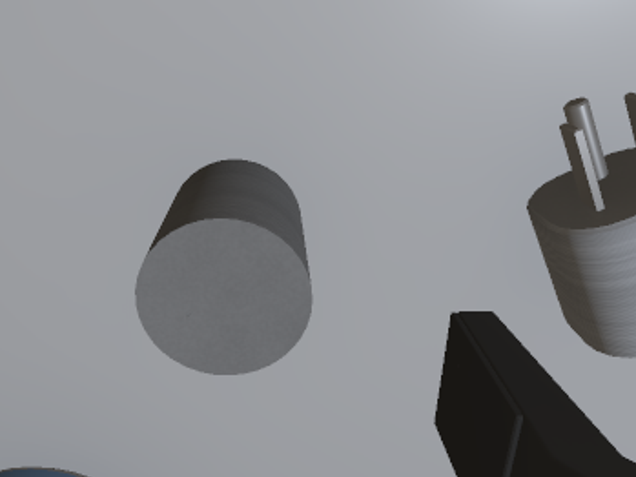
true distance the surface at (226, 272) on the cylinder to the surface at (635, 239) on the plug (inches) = 3
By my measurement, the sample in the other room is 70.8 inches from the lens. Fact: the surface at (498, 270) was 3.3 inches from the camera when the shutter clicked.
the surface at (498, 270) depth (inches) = 3.3
